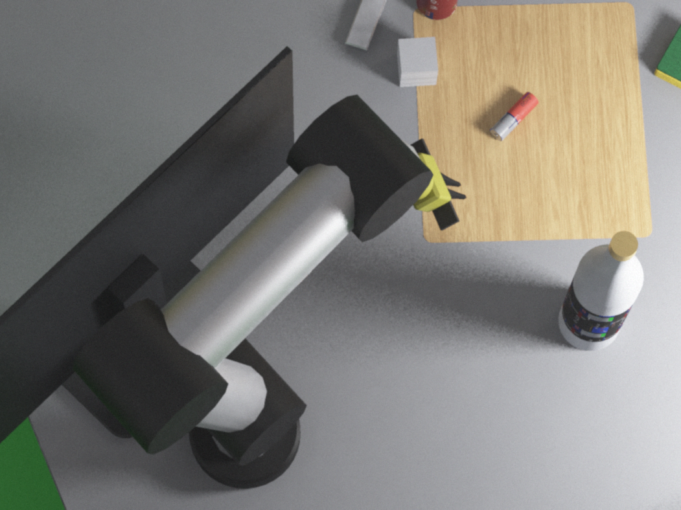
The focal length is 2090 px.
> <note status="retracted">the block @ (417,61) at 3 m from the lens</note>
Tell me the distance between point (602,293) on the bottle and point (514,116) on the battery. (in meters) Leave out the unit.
0.35
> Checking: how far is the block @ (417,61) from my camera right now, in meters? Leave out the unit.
2.63
